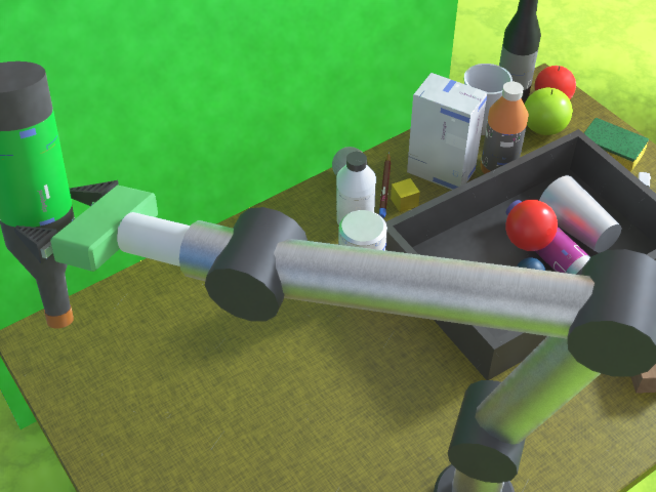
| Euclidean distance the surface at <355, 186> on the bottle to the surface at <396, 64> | 1.9 feet |
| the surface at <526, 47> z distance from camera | 5.1 feet |
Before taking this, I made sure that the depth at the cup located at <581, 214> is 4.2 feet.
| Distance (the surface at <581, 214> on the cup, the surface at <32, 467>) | 3.6 feet |
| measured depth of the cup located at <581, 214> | 4.2 feet |
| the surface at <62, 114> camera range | 4.5 feet |
